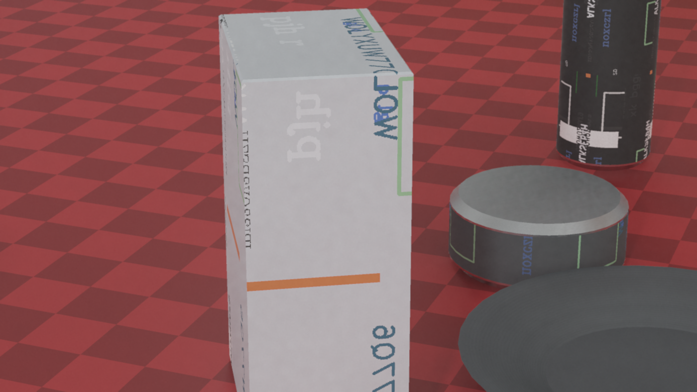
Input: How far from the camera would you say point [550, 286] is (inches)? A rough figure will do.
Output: 27
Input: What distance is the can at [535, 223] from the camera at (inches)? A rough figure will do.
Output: 28
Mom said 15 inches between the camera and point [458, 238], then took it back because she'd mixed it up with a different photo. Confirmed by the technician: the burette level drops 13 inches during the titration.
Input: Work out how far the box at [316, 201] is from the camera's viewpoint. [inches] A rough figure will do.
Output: 21
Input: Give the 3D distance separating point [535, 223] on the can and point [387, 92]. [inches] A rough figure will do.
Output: 8
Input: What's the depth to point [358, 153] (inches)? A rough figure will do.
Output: 21
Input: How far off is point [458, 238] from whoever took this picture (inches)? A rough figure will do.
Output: 29
